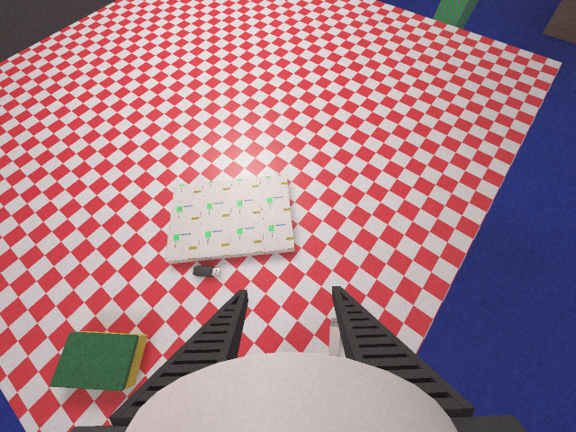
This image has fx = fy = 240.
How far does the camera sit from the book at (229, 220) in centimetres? around 41 cm
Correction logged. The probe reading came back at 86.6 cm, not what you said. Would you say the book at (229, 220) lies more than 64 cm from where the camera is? yep
